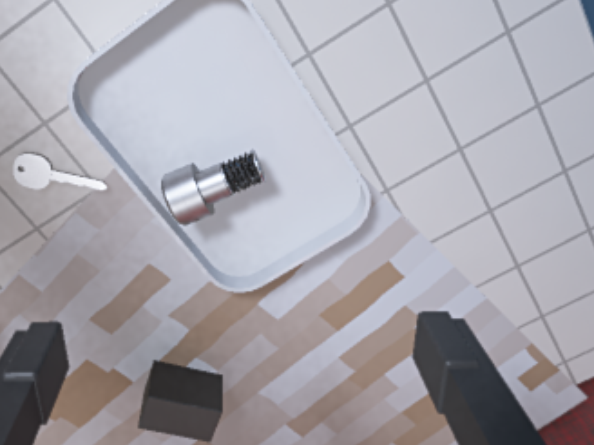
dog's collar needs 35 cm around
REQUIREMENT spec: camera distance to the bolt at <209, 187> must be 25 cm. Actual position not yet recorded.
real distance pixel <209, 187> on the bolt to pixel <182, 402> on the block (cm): 15
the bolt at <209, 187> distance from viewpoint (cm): 30
